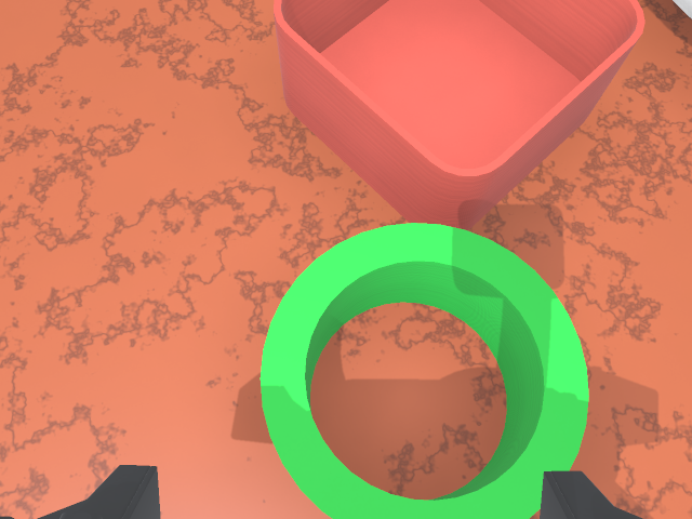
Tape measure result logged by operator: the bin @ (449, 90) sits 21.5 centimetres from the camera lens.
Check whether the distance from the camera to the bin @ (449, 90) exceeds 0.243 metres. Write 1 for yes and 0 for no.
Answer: 0
